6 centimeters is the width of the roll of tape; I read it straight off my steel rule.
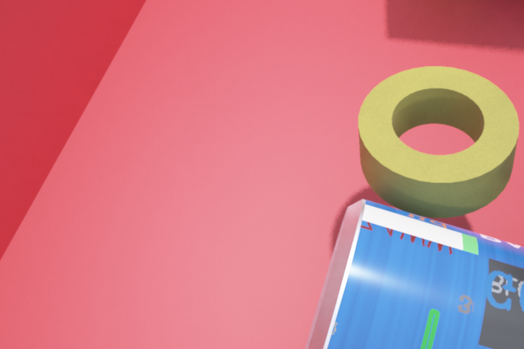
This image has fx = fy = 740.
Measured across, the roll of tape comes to 6 centimeters.
